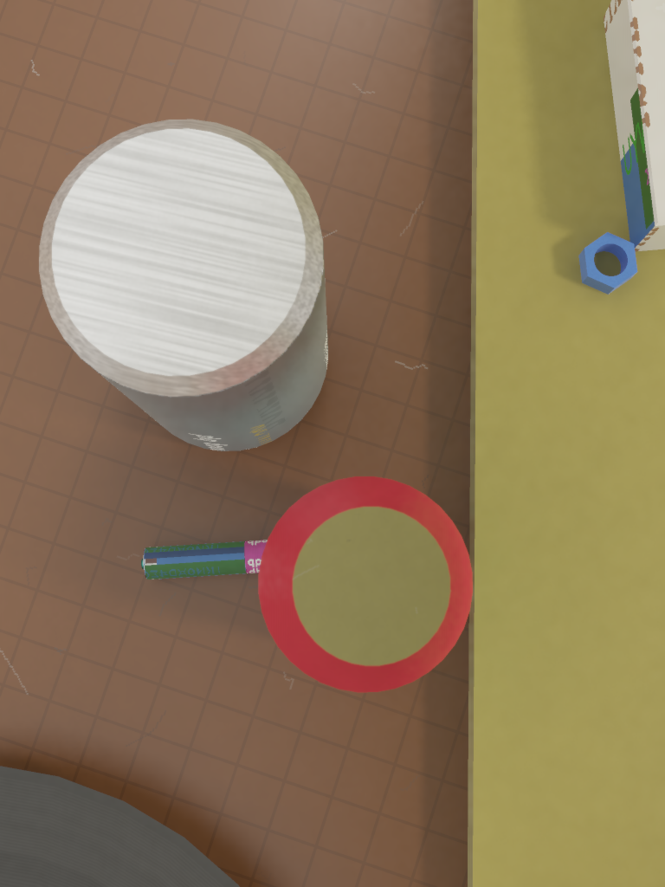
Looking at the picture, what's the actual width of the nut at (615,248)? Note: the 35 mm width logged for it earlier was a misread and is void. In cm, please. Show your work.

Depth ≈ 35.3 cm
Endpoints: (582, 281), (633, 245)
Size in the image = √((633 − 582)² + (281 − 245)²) = 62 px
Focal length ≈ 1100 px
Physical size = depth × size in the image ÷ focal length = 35.3 × 62 ÷ 1100 = 2.0 cm
